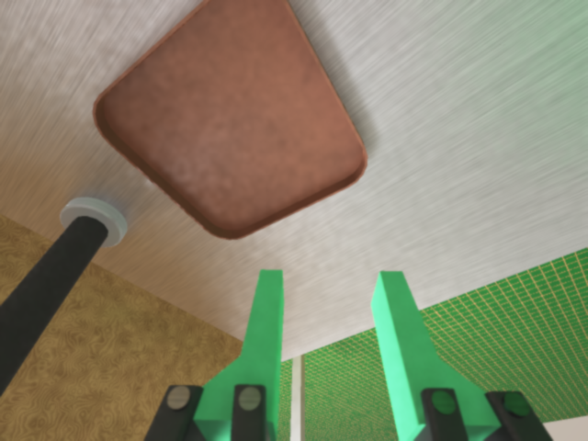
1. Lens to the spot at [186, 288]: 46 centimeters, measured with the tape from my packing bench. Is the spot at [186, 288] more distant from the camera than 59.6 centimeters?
no
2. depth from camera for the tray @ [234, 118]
~28.3 centimeters
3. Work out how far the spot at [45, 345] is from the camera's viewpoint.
~41.9 centimeters
